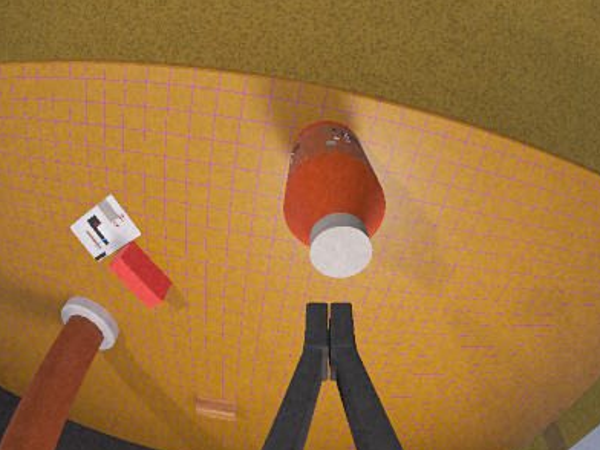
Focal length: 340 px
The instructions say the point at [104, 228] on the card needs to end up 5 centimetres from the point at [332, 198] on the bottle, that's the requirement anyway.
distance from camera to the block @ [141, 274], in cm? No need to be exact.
33 centimetres
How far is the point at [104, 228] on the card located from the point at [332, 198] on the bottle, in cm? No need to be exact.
28 centimetres
